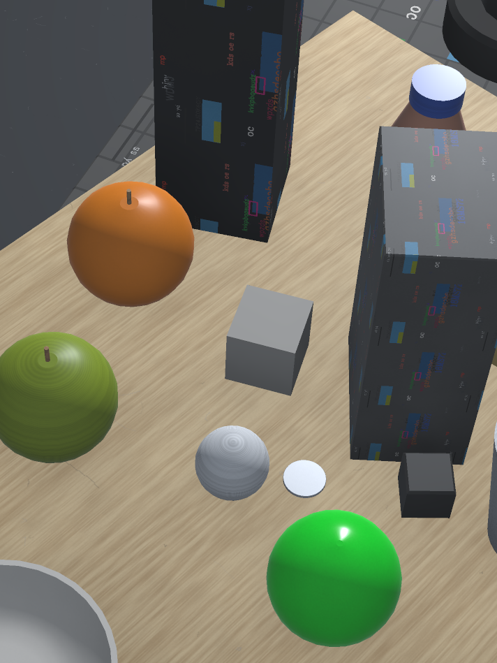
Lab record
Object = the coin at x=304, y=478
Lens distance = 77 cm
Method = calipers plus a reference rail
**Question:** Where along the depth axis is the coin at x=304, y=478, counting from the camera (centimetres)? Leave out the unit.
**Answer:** 77

